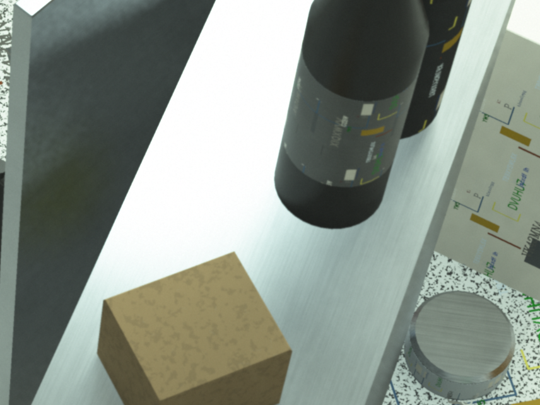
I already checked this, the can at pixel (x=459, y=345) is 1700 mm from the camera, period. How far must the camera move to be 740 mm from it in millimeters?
960
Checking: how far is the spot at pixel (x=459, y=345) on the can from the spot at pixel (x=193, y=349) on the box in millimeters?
681
